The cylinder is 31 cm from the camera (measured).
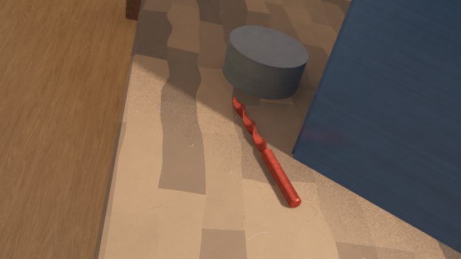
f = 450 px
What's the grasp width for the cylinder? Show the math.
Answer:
Distance ≈ 31.0 cm, as given
Endpoints: (227, 50), (301, 75)
Size in the image = √((301 − 227)² + (75 − 50)²) = 78 px
Actual size = distance × size in the image / focal length = 31.0 × 78 / 450 = 5.4 cm
